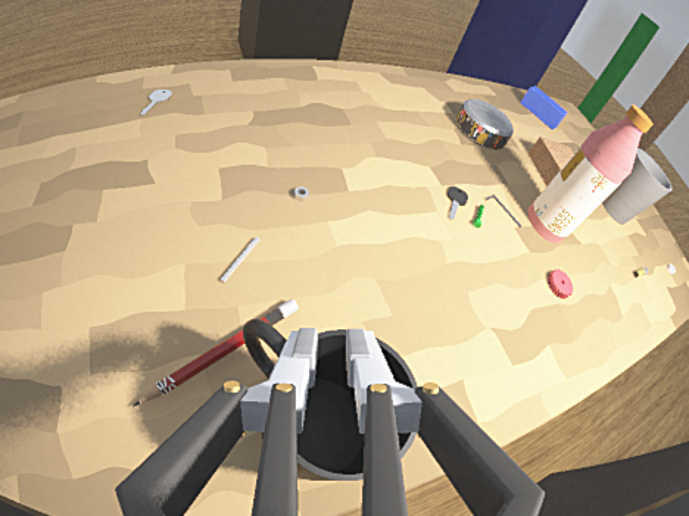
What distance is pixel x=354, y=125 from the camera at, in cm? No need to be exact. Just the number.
45
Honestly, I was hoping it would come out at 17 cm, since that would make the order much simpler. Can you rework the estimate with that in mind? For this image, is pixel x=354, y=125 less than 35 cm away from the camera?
No.
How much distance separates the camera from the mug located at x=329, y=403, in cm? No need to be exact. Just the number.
25
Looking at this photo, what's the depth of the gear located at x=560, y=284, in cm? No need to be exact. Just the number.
38
